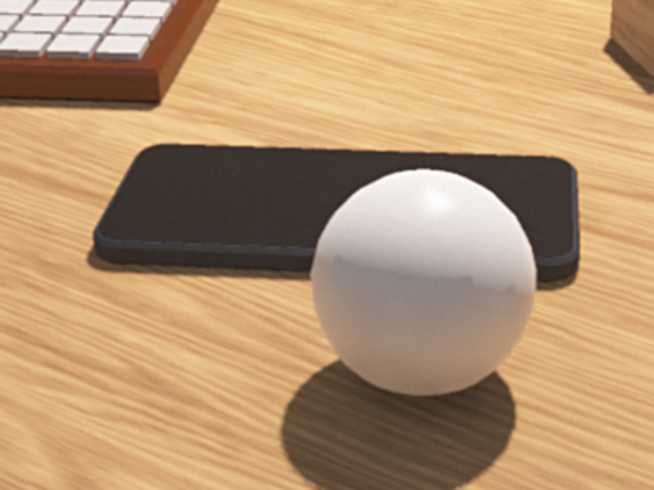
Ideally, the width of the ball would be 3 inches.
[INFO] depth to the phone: 18 inches
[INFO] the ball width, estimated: 2 inches
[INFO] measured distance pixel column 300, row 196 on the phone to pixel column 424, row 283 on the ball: 5 inches
